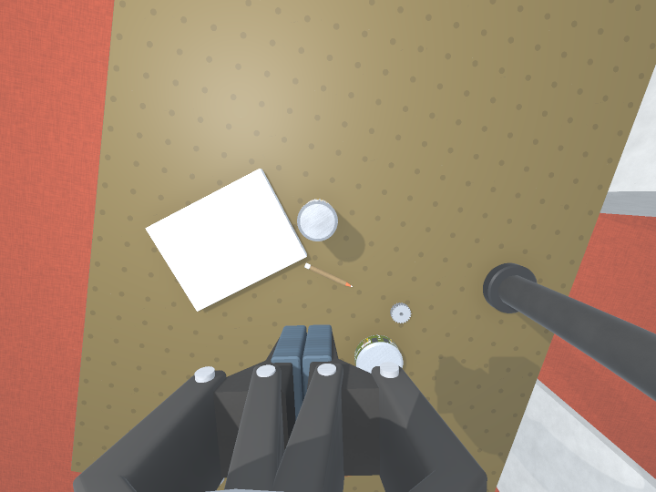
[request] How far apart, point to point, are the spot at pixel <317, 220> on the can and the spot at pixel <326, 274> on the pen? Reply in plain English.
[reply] The direct distance between the spot at pixel <317, 220> on the can and the spot at pixel <326, 274> on the pen works out to 16.5 cm.
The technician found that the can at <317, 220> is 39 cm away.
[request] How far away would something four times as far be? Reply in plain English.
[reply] Going by the figure you gave, it's 156 cm.
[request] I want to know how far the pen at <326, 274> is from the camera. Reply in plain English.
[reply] The camera sees the pen at <326, 274> at a depth of 53.6 cm.
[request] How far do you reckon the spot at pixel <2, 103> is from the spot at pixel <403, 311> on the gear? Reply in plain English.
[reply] The distance from the spot at pixel <403, 311> on the gear to the spot at pixel <2, 103> is 192 cm.
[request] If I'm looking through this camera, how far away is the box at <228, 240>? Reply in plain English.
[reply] The box at <228, 240> sits 50.5 cm from the camera.
